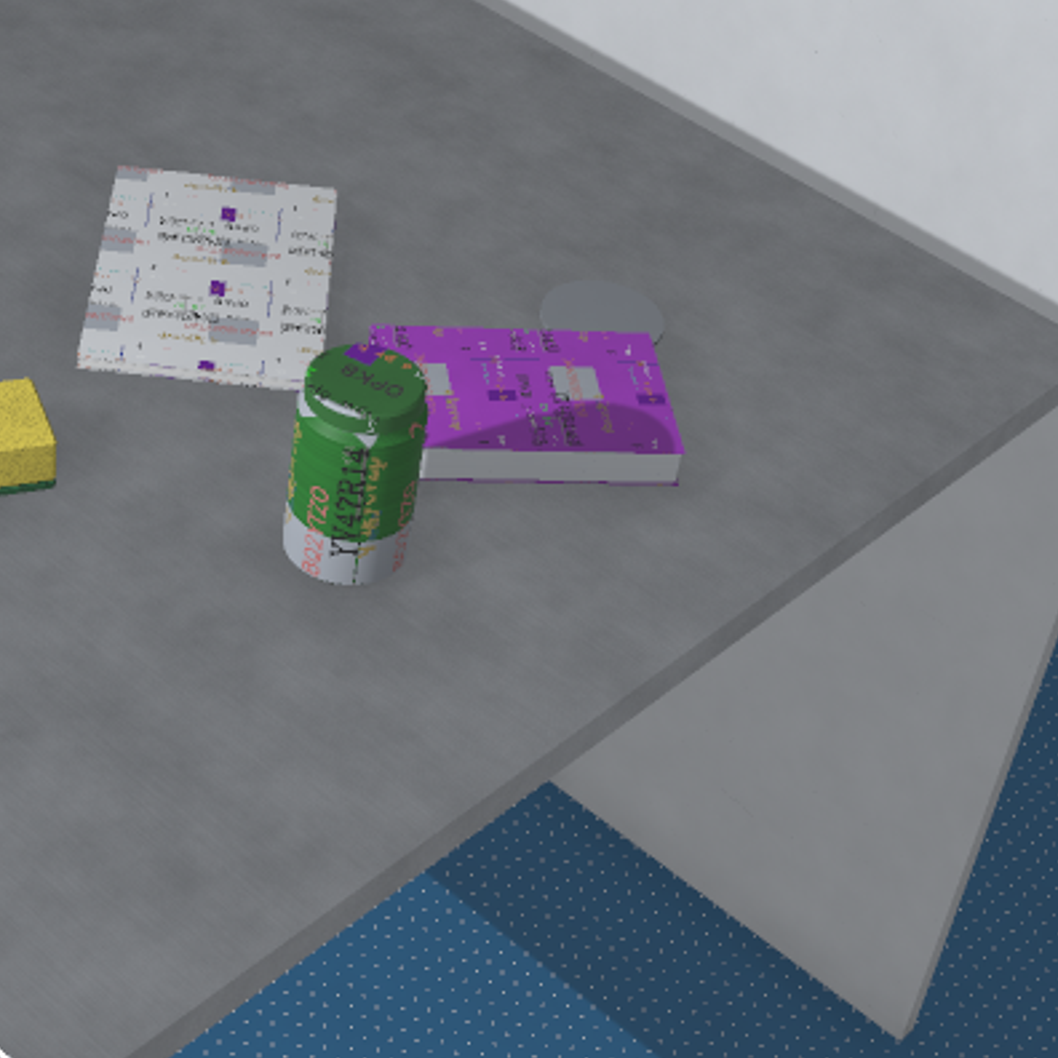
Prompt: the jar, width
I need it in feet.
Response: 0.2 feet

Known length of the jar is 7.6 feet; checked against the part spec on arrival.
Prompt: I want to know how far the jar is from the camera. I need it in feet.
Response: 4.6 feet

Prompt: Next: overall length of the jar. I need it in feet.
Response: About 0.5 feet, going by the photo. Is 7.6 feet a typo?

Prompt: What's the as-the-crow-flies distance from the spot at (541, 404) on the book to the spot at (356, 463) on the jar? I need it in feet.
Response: 0.7 feet

